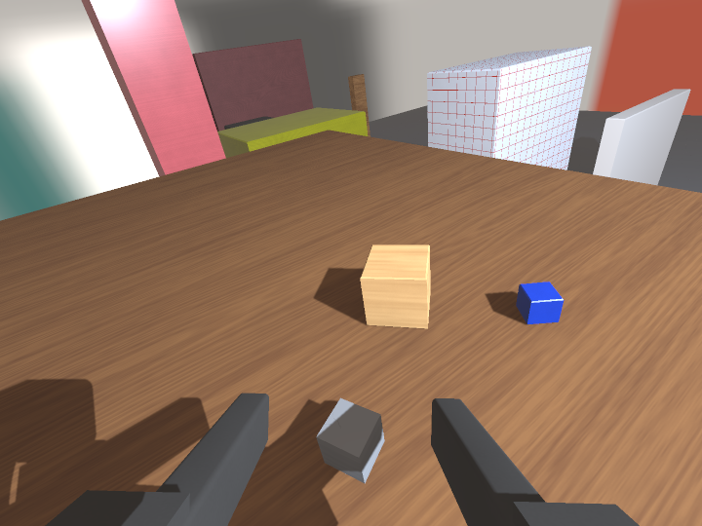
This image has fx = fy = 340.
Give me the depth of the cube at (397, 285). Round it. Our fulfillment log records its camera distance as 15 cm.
15 cm
